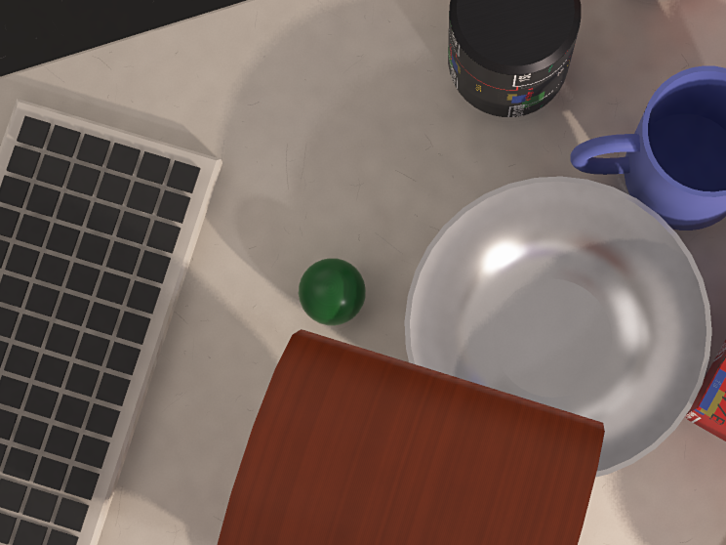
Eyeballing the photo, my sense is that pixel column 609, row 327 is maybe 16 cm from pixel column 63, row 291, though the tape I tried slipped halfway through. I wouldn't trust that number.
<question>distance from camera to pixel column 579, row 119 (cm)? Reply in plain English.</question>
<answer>Pixel column 579, row 119 is at a depth of 116.9 cm.</answer>
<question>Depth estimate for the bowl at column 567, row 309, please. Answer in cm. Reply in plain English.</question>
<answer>Relative to the camera, the bowl at column 567, row 309 sits at a depth of 114.8 cm.</answer>
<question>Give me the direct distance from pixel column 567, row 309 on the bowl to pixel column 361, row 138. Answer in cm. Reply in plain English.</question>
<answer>The 3D distance between pixel column 567, row 309 on the bowl and pixel column 361, row 138 comes to 16.3 cm.</answer>
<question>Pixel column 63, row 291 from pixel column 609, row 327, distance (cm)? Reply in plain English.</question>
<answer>Taking depth into account, pixel column 63, row 291 and pixel column 609, row 327 are 32.5 cm apart.</answer>
